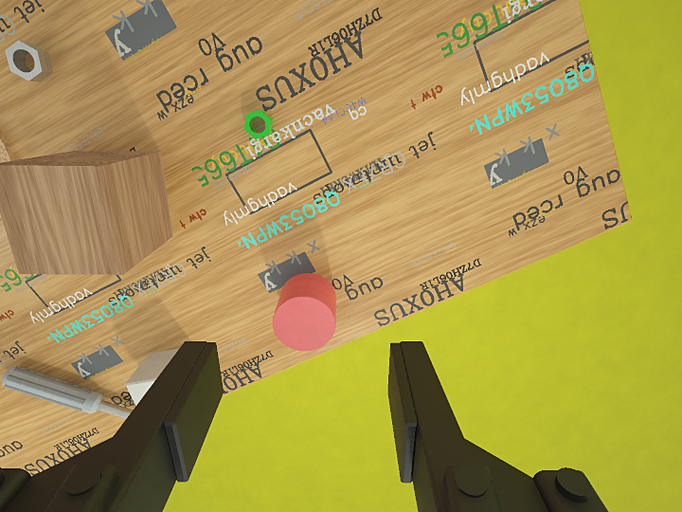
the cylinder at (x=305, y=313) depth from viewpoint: 26.4 centimeters.
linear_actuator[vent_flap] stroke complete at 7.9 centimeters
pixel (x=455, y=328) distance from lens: 125.4 centimeters.
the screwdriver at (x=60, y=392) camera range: 31.7 centimeters.
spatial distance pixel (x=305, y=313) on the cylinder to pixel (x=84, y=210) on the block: 14.1 centimeters.
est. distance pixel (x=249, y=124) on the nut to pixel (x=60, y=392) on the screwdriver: 26.7 centimeters.
